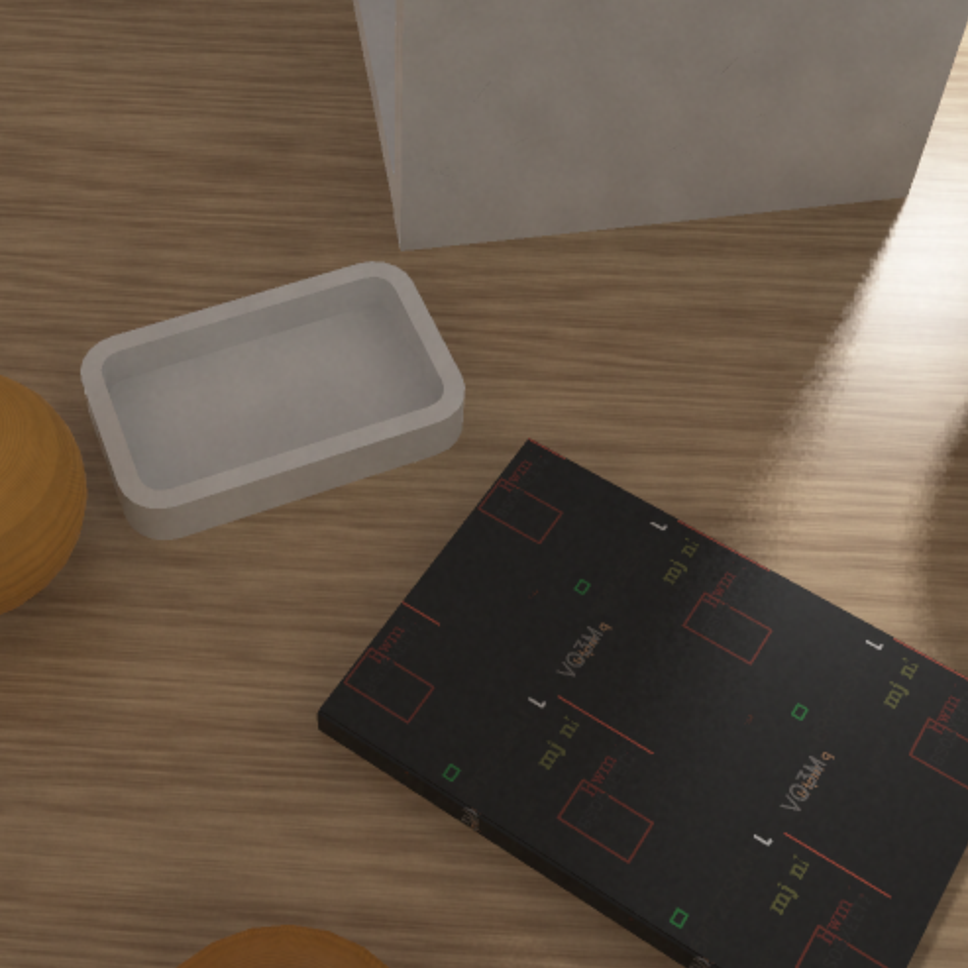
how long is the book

18cm

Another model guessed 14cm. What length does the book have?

18cm

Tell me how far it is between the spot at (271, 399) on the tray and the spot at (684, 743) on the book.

18.8cm

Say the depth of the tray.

62.1cm

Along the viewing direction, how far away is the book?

52.9cm

